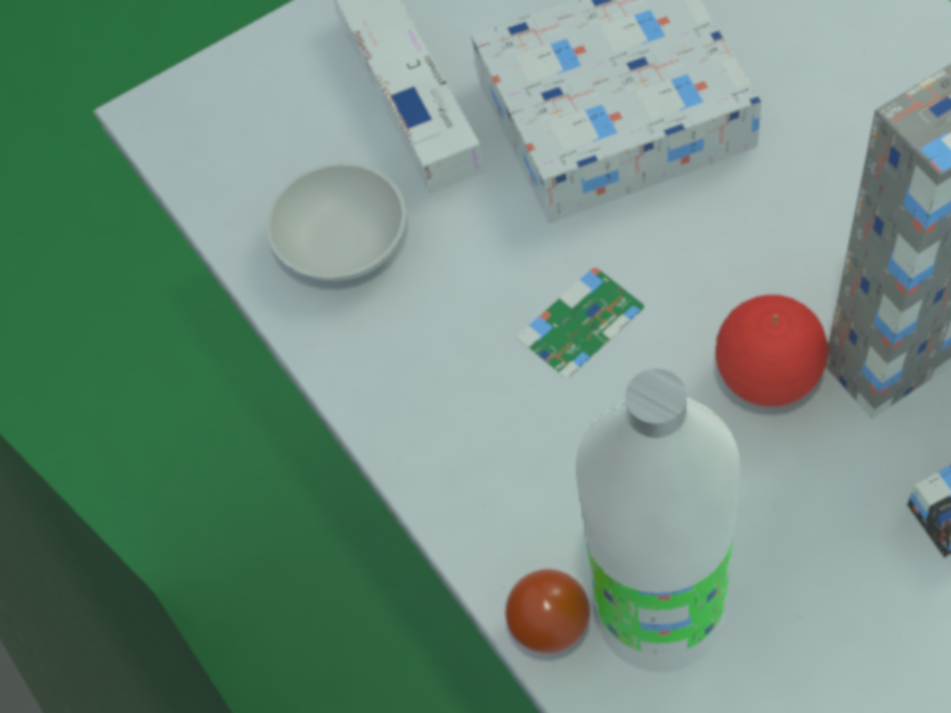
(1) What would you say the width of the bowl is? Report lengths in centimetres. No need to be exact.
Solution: approx. 10cm
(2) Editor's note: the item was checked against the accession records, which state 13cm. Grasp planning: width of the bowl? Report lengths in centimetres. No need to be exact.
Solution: 13cm
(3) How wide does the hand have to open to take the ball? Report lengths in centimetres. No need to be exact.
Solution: approx. 7cm
